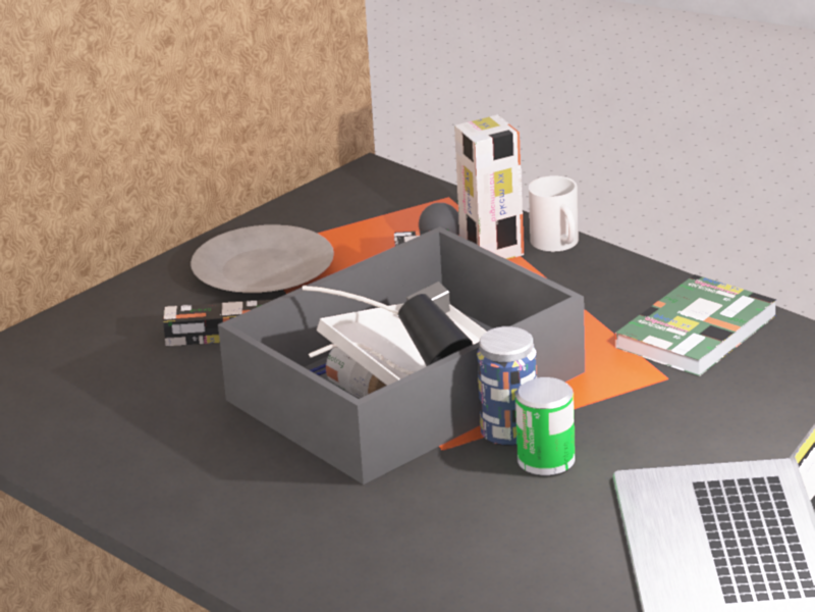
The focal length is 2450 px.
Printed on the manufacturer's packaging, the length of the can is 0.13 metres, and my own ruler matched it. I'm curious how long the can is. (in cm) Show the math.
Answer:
Real size = 13.0 cm (your figure)
So the length is 13.0 cm.
